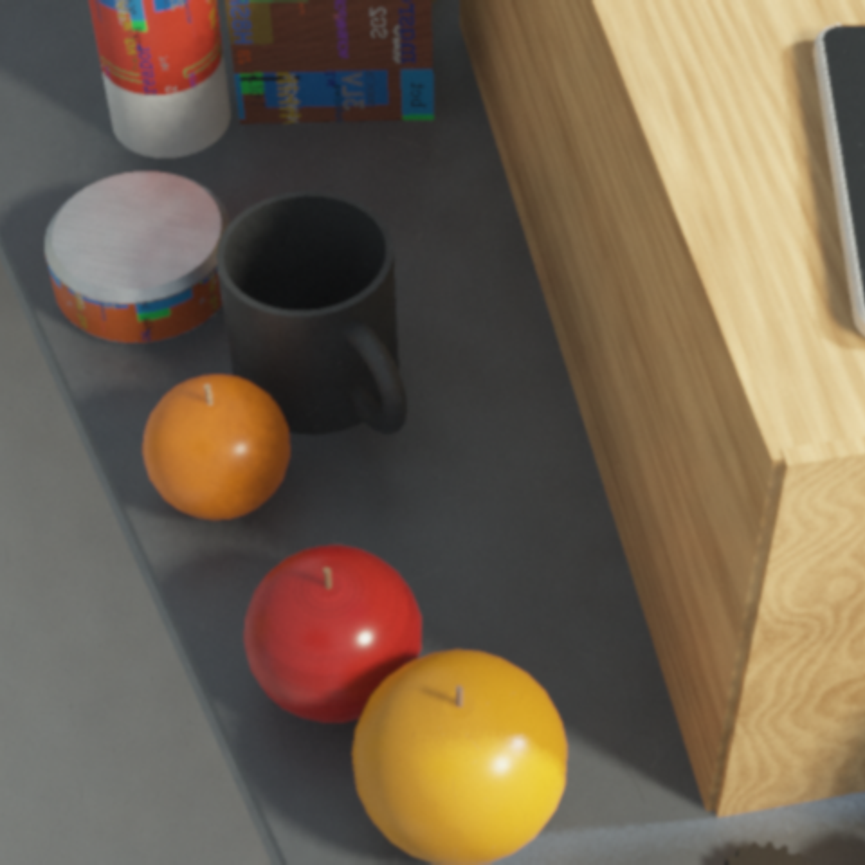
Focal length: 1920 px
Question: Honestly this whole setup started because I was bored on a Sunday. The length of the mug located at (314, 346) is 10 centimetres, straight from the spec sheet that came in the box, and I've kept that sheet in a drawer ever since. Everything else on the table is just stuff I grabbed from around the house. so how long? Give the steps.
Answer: True size = 10.0 cm (given)
So the length is 10.0 cm.
